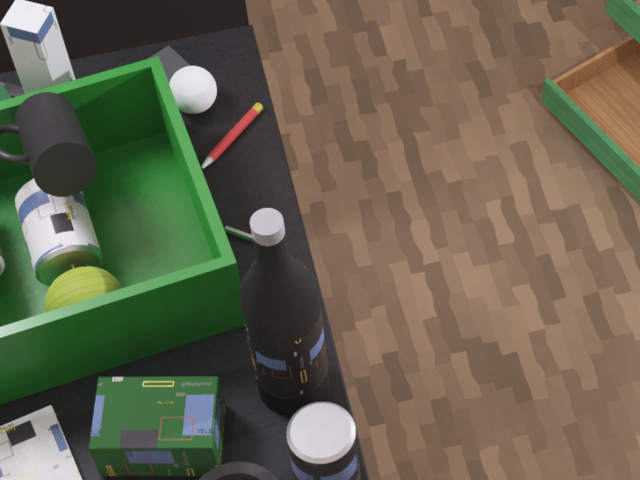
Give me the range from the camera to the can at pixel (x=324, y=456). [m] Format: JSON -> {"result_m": 1.4}
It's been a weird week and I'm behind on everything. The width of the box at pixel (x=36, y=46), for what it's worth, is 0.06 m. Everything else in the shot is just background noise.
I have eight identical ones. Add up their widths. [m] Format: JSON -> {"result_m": 0.48}
